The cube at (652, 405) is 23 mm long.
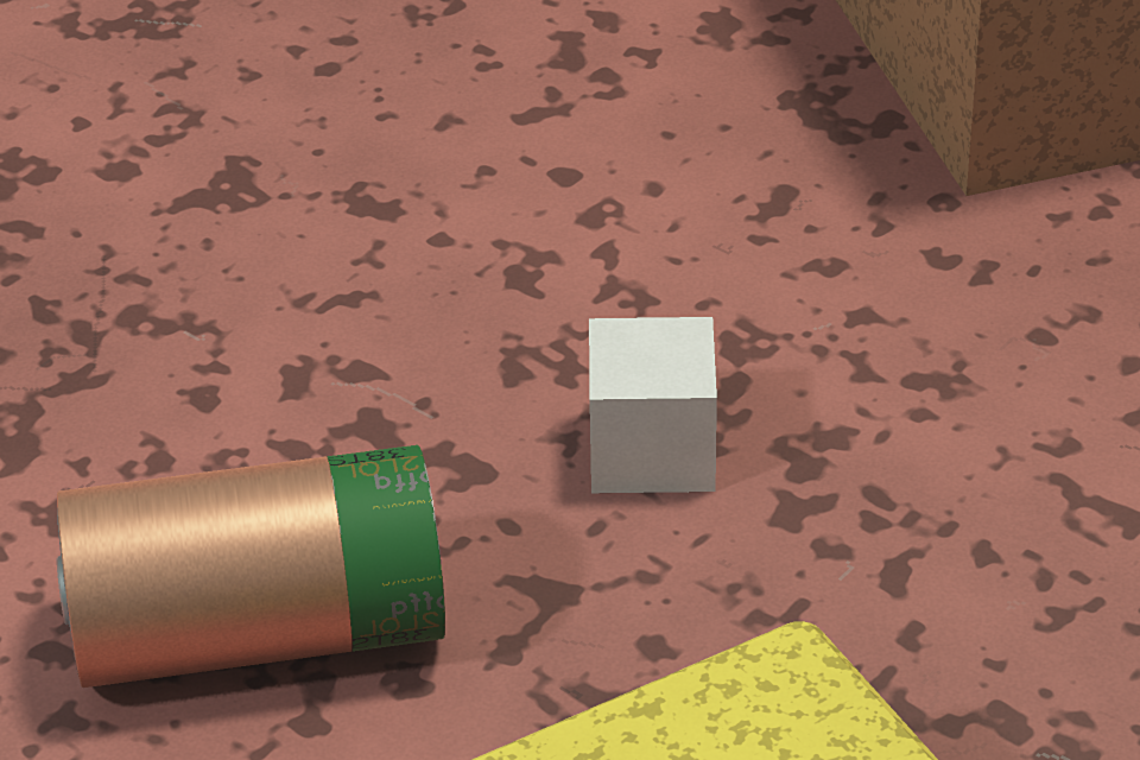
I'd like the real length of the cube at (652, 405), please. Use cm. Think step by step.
Actual span = 2.3 cm (from the question)
So the length is 2.3 cm.
